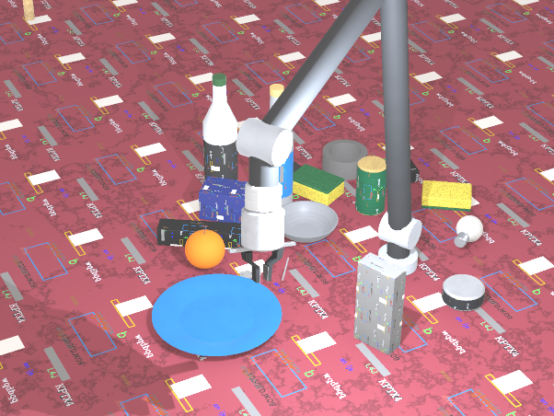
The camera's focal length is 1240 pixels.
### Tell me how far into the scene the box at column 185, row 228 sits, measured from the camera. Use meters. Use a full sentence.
Relative to the camera, the box at column 185, row 228 sits at a depth of 2.64 metres.

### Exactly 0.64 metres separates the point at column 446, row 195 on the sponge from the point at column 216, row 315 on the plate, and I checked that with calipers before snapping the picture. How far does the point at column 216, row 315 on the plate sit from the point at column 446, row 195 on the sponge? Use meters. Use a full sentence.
From the point at column 446, row 195 on the sponge to the point at column 216, row 315 on the plate it is 0.64 metres.

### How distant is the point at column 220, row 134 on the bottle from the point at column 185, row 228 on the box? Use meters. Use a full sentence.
The point at column 185, row 228 on the box and the point at column 220, row 134 on the bottle are 0.22 metres apart.

